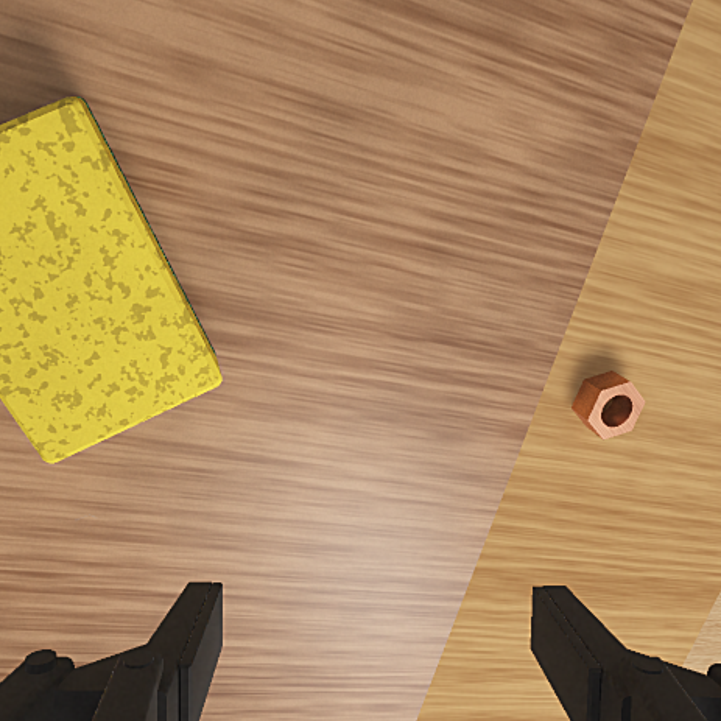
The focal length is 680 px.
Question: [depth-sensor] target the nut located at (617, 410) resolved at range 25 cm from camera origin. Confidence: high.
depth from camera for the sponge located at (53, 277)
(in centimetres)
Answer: 16

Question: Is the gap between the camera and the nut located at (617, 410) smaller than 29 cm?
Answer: Yes

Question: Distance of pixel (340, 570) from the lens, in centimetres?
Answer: 25

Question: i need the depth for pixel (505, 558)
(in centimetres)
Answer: 27

